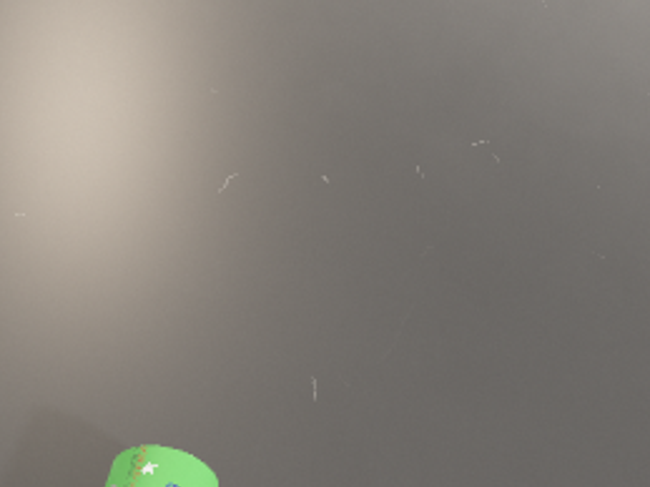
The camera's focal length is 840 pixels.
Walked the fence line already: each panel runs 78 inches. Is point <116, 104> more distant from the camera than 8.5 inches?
yes
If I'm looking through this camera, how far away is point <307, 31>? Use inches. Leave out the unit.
12.9
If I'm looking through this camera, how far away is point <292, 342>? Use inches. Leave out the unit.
8.2
